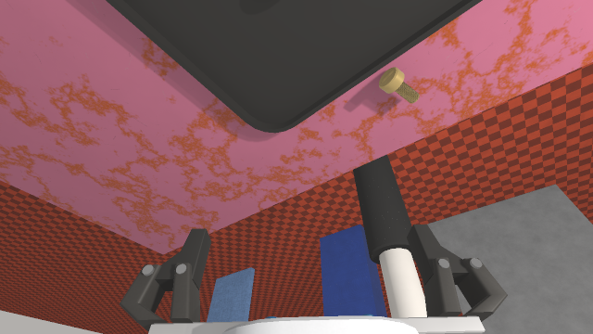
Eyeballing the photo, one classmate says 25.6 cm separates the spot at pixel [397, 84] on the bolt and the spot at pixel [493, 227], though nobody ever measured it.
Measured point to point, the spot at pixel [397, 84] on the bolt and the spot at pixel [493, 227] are 152.3 cm apart.
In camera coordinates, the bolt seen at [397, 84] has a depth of 24.6 cm.
